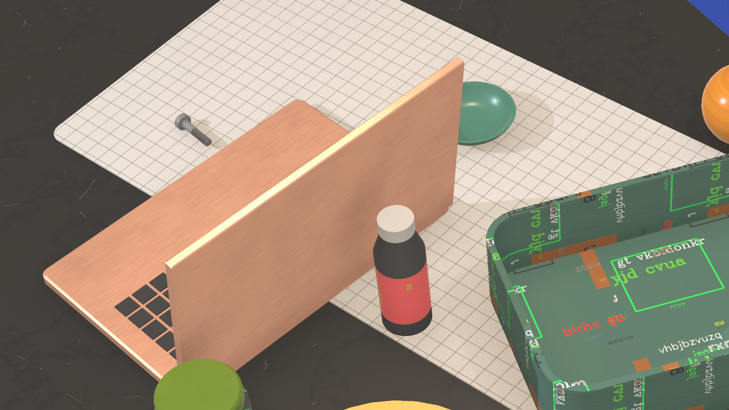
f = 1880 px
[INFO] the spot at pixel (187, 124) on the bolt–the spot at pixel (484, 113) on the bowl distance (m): 0.28
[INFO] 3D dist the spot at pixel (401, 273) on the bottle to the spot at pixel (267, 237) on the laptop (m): 0.12
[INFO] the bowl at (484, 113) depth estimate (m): 1.75
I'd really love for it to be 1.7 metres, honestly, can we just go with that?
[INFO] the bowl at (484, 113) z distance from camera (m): 1.75
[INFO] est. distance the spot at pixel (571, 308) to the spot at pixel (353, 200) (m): 0.21
